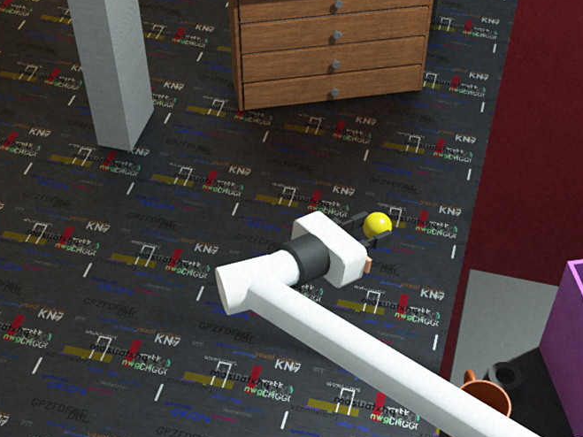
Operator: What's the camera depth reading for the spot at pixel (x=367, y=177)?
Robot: The spot at pixel (x=367, y=177) sits 119.8 inches from the camera.
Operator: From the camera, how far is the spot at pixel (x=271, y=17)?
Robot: The camera is separated from the spot at pixel (x=271, y=17) by 117.6 inches.
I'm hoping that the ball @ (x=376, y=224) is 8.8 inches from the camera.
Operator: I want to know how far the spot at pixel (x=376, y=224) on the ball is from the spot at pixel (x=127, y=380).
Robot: As the crow flies, the spot at pixel (x=376, y=224) on the ball to the spot at pixel (x=127, y=380) is 52 inches.
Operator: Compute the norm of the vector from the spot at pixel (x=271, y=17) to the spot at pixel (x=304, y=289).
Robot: The distance from the spot at pixel (x=271, y=17) to the spot at pixel (x=304, y=289) is 34.3 inches.
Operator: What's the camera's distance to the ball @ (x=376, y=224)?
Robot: The ball @ (x=376, y=224) sits 55.4 inches from the camera.
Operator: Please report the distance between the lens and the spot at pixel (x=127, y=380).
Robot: The range from the camera to the spot at pixel (x=127, y=380) is 99.5 inches.
